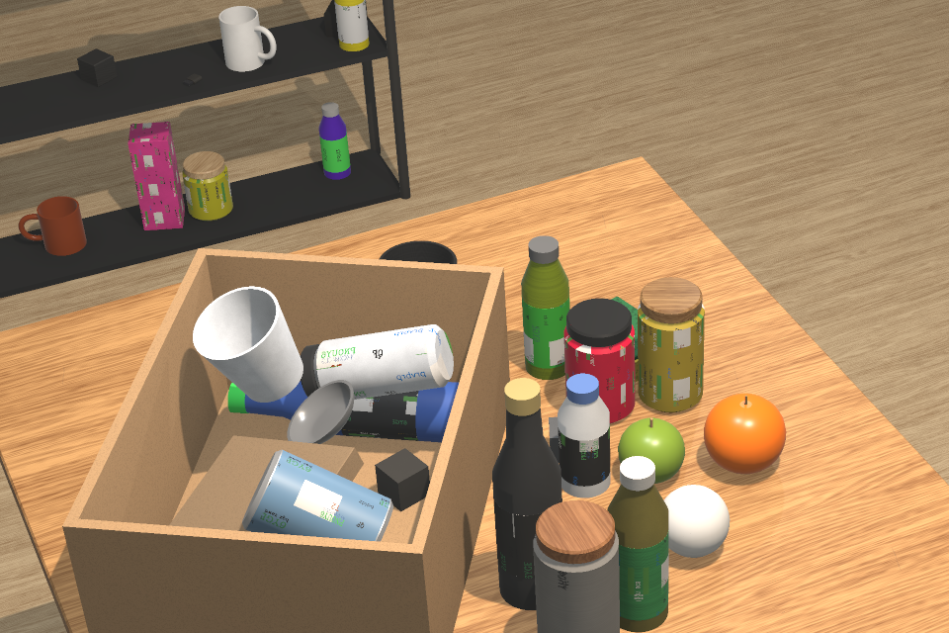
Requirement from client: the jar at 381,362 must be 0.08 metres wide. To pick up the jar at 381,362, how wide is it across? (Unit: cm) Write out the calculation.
Depth ~ 192.8 cm
Opposite edges: (372, 334), (380, 394)
Span in the image = sqrt((380 - 372)**2 + (394 - 334)**2) = 61 px
Focal length ~ 2050 px
Physical span = depth * span in the image / focal length = 192.8 * 61 / 2050 = 5.7 cm
